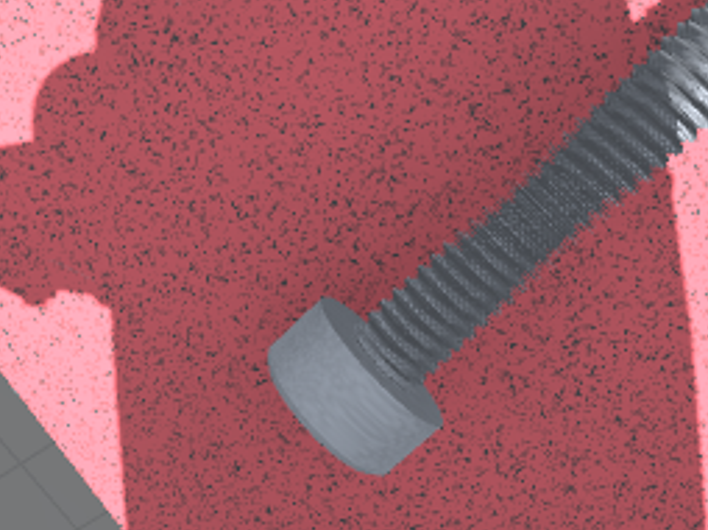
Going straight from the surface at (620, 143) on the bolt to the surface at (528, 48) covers 33 millimetres.
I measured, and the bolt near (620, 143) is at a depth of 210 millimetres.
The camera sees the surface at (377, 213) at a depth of 237 millimetres.
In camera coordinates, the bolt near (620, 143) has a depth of 210 millimetres.
